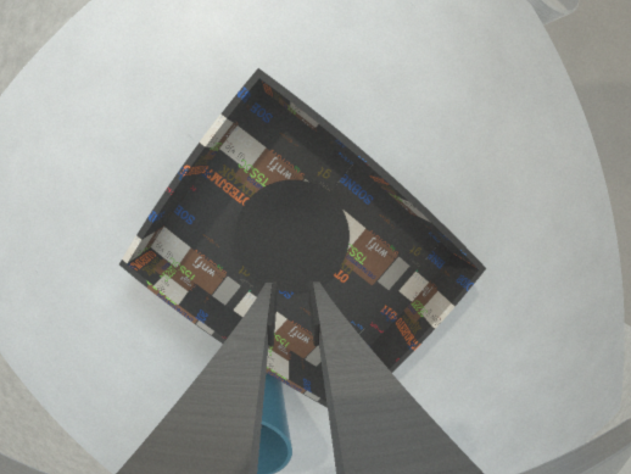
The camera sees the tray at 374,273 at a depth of 11 inches.
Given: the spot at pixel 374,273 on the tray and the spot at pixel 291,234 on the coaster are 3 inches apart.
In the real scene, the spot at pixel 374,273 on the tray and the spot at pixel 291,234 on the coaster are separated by 3 inches, point to point.
